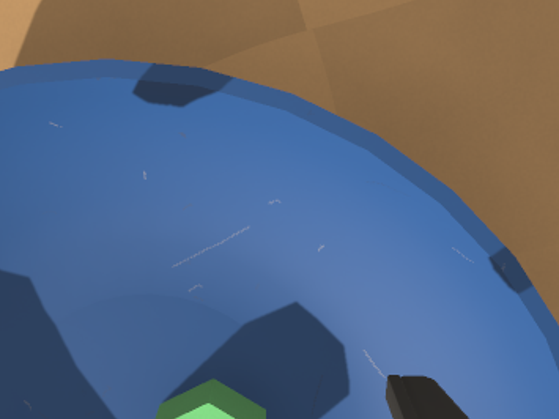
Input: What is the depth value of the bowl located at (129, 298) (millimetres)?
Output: That's 178 millimeters.
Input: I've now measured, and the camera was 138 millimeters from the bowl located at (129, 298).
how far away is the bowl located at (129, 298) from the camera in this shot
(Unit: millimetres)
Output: The answer is 138 millimeters.
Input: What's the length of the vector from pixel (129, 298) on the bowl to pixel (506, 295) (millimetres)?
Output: I get 65 millimeters.
